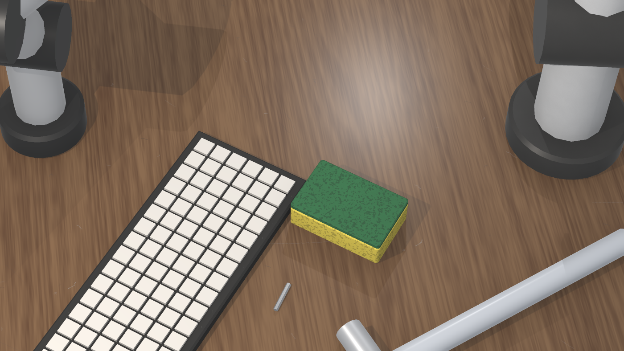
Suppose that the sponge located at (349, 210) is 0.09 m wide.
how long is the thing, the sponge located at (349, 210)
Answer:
0.13 m
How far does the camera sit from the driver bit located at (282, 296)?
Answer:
1.88 m
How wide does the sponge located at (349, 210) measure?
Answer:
0.09 m
